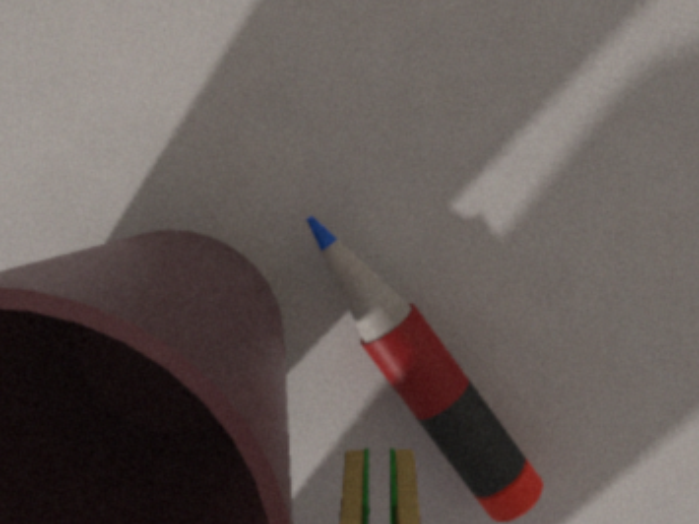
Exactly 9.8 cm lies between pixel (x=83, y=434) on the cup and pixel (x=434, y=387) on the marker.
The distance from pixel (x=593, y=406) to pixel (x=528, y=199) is 6.7 cm.
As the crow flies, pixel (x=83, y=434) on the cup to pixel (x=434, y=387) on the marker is 9.8 cm.
